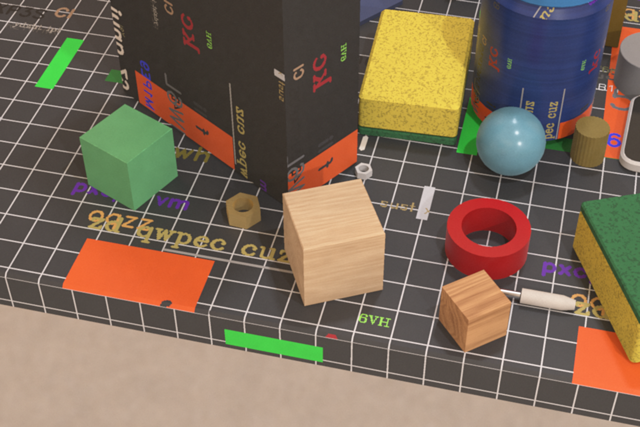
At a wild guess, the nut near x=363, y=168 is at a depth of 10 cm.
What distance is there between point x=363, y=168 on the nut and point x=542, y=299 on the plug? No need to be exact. Approx. 15 cm.
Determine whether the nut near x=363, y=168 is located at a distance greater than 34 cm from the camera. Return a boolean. True
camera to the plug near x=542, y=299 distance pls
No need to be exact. Approx. 67 cm.
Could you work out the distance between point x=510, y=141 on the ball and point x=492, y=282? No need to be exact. Approx. 11 cm.
